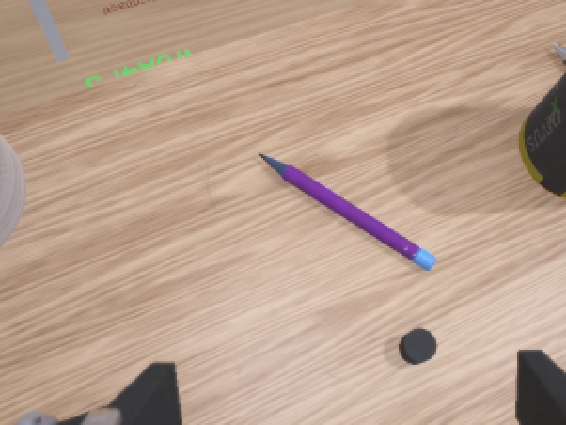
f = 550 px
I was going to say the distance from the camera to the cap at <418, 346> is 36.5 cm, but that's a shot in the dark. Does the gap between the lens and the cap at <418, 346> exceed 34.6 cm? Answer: No
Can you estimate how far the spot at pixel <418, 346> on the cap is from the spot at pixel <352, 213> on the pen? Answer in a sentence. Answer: The 3D distance between the spot at pixel <352, 213> on the pen and the spot at pixel <418, 346> on the cap comes to 7.9 cm.
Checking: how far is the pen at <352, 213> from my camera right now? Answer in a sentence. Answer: In camera coordinates, the pen at <352, 213> has a depth of 29.6 cm.
